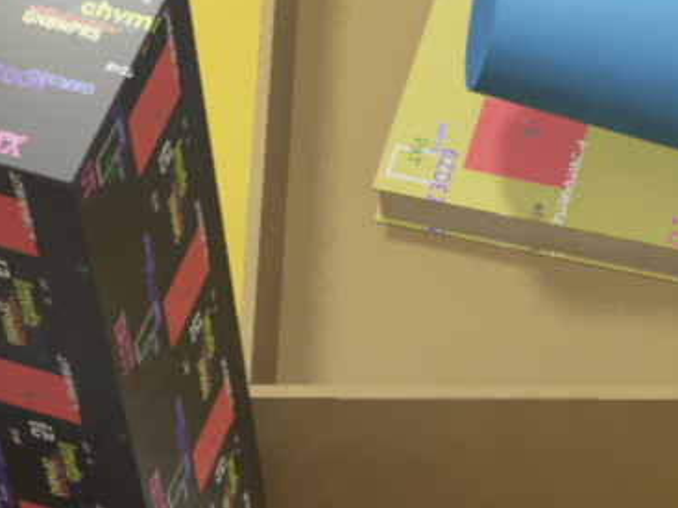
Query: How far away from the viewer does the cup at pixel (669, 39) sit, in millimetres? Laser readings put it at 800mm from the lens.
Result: 800mm
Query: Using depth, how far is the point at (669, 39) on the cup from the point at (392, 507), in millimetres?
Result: 160mm
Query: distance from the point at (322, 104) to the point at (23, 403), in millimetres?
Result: 292mm
